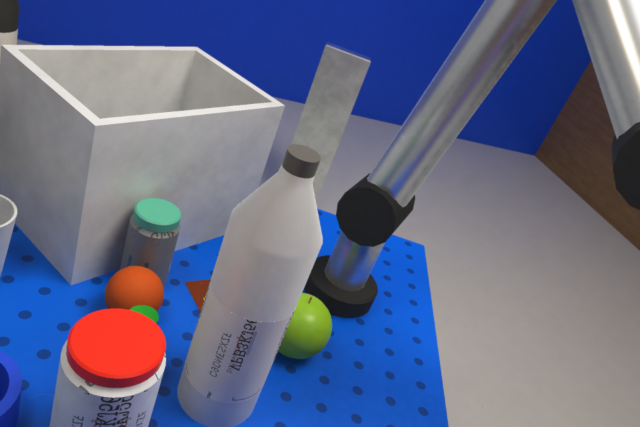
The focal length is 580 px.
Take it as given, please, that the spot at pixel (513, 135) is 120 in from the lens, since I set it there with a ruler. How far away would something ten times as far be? 1200 in
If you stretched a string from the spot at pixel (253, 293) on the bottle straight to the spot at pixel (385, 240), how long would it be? approximately 8.5 in
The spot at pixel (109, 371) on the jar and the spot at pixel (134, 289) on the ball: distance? approximately 6.4 in
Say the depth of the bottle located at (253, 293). approximately 15.6 in
